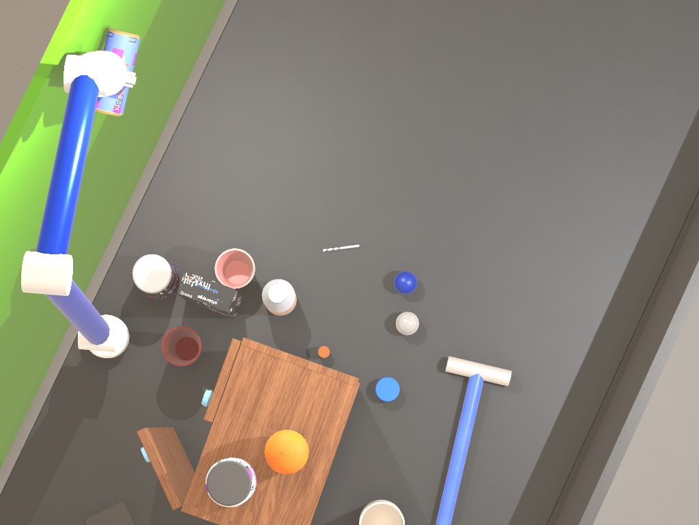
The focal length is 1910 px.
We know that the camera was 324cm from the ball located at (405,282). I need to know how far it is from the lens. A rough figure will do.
324cm
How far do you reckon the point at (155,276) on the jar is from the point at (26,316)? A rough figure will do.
50cm
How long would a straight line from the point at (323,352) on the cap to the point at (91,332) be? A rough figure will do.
44cm
